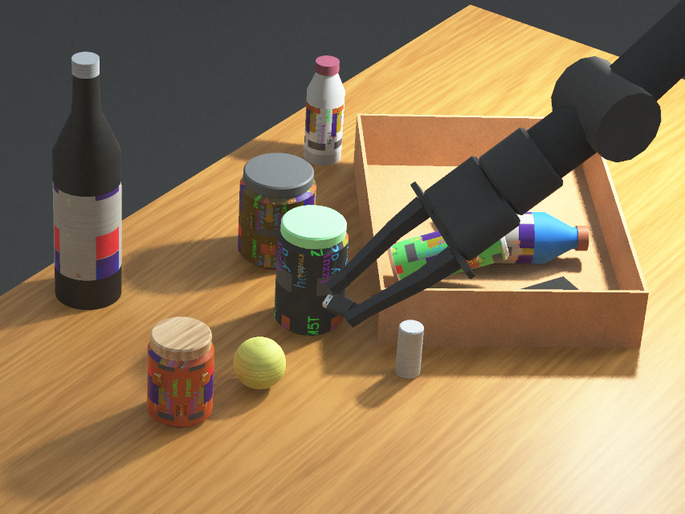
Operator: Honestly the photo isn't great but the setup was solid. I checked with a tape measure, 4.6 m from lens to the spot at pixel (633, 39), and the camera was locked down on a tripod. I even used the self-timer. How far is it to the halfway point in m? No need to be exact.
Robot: 2.3 m.
